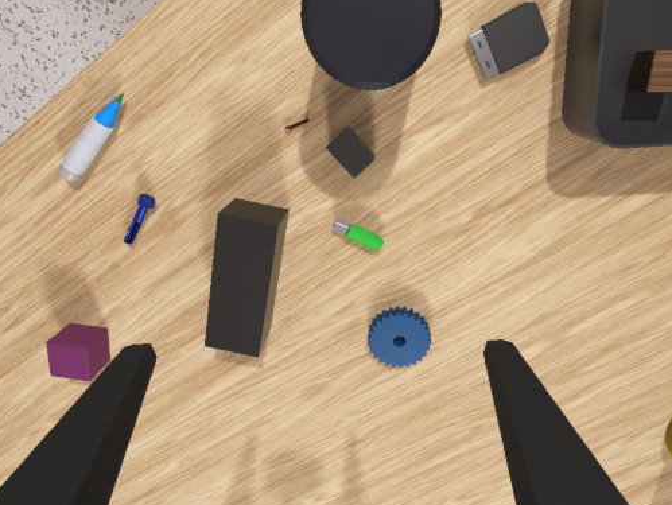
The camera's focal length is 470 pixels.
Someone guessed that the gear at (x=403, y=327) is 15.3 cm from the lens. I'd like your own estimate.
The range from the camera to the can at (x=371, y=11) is 24.2 cm.
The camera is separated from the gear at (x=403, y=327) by 41.6 cm.
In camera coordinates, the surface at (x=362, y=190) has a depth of 38.9 cm.
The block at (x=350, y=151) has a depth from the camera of 35.4 cm.
